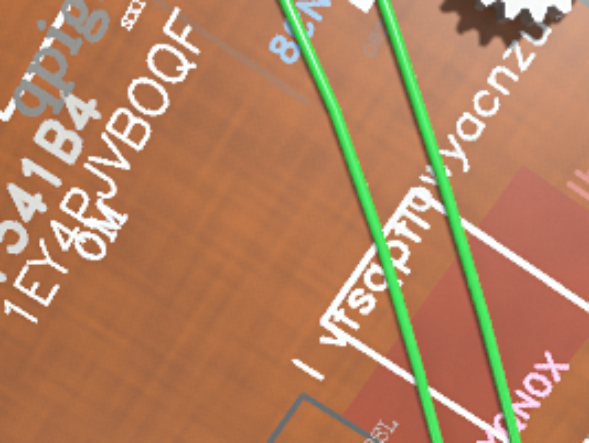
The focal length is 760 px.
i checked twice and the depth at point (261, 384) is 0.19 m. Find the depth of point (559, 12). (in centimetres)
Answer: 15.7 centimetres
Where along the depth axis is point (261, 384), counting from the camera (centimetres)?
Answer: 19 centimetres
